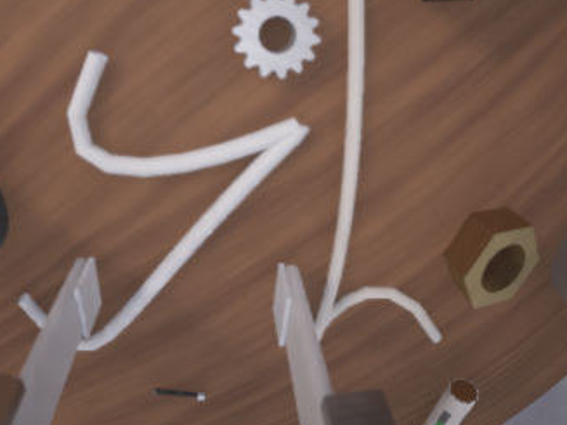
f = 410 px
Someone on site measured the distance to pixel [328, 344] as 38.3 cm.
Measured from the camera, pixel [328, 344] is 38.3 cm away.
